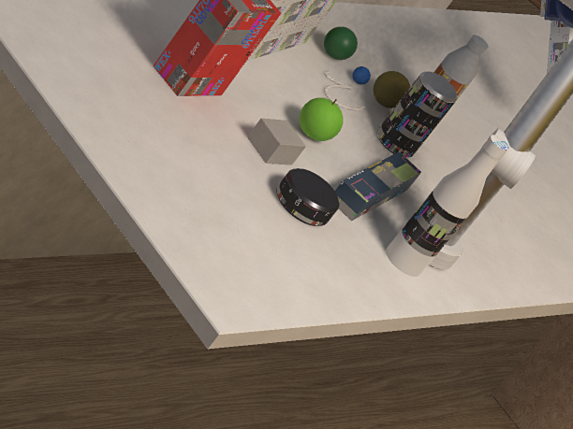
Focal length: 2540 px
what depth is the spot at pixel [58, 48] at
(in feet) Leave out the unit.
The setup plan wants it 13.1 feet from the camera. 11.3
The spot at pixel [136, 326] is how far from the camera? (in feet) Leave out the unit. 14.9
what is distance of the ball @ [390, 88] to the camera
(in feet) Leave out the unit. 12.6
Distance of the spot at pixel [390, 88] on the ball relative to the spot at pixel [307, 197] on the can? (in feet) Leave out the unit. 1.5
